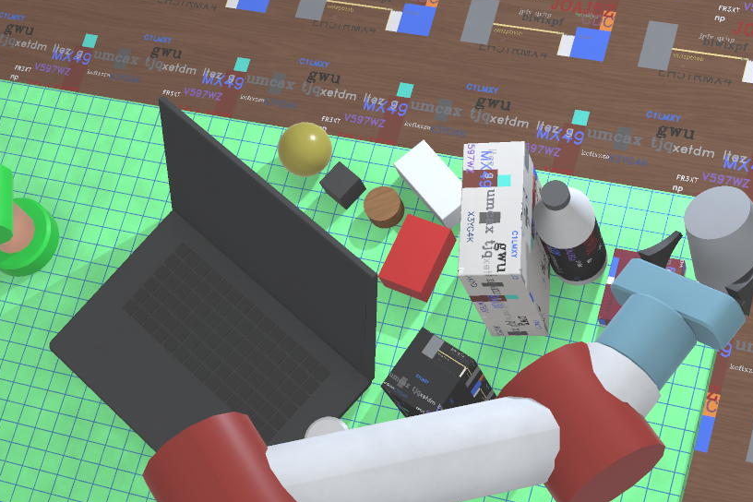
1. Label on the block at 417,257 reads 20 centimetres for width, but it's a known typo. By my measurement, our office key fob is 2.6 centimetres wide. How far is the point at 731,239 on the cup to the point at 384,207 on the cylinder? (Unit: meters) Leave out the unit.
0.57
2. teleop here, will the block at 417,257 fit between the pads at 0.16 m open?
yes
